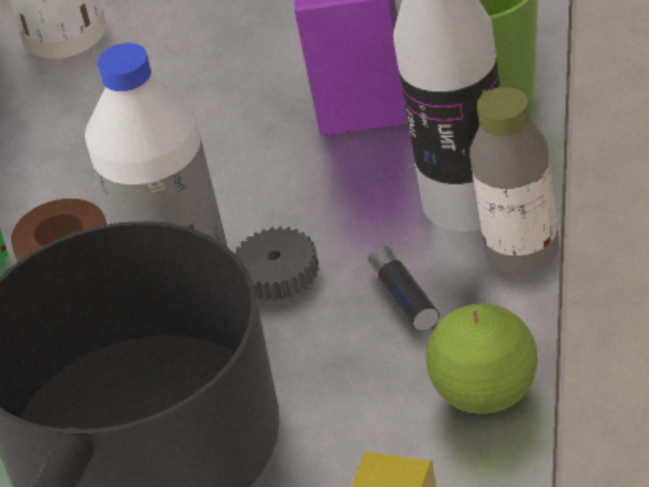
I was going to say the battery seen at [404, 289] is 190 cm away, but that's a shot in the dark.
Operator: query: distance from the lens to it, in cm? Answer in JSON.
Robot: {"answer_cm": 146}
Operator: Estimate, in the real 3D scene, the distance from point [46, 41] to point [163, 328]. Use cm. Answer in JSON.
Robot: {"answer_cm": 32}
